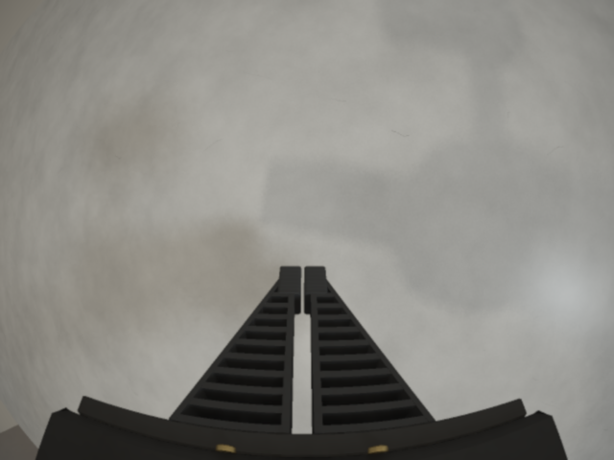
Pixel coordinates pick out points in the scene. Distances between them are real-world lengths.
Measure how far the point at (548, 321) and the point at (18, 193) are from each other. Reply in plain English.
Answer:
The vector from the point at (548, 321) to the point at (18, 193) has a length of 0.6 m.
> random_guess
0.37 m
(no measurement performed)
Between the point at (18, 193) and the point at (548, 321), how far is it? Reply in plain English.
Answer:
A string stretched from the point at (548, 321) to the point at (18, 193) would measure 0.6 m.
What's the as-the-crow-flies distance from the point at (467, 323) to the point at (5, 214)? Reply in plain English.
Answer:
A straight line from the point at (467, 323) to the point at (5, 214) would be 0.63 m long.
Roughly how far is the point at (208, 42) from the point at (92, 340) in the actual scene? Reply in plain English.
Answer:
The 3D distance between the point at (208, 42) and the point at (92, 340) comes to 0.3 m.
